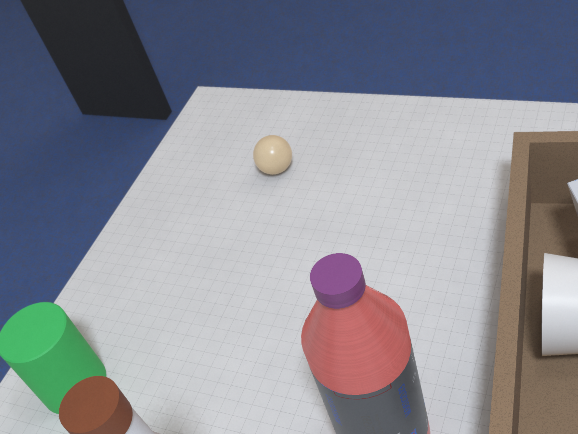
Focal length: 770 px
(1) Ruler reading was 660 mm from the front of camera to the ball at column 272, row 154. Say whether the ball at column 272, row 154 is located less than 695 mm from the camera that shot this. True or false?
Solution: True.
